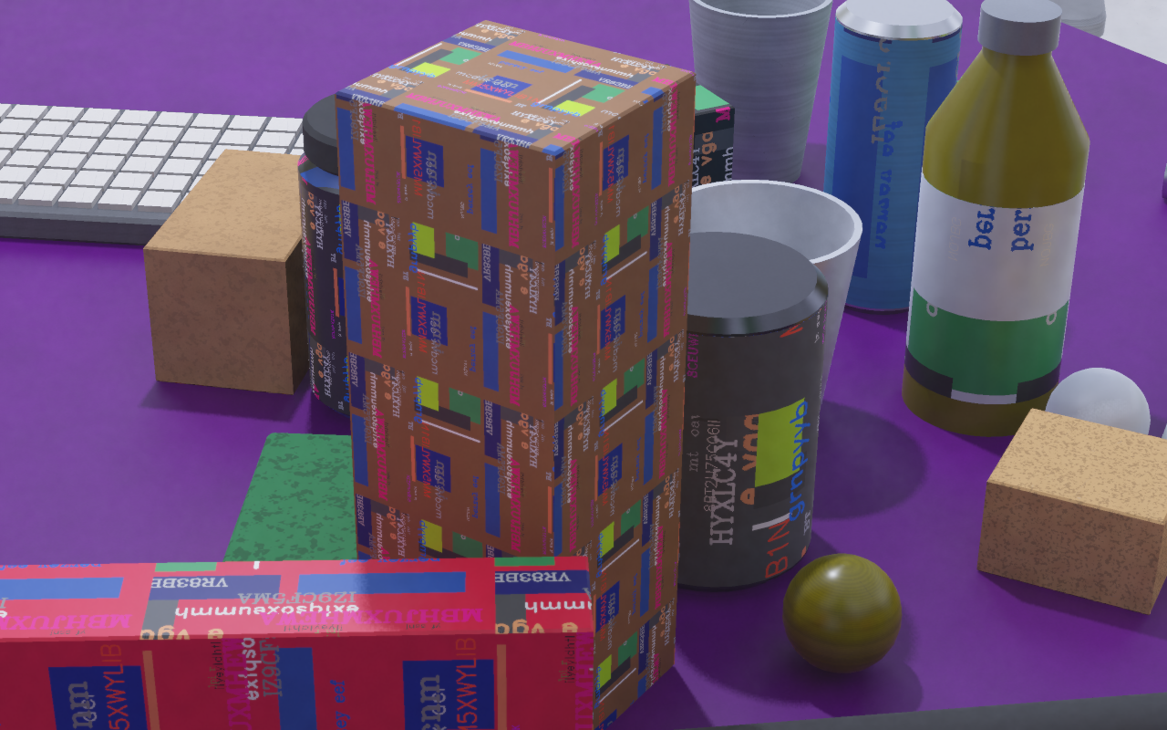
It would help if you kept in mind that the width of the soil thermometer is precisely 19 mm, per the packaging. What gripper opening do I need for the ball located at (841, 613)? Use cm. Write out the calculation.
Depth ≈ 72.6 cm
Endpoints: (799, 570), (884, 655)
Apparent span = √((884 - 799)² + (655 - 570)²) = 120 px
Focal length ≈ 2200 px
True span = depth · apparent span / focal length = 72.6 · 120 / 2200 = 4.0 cm
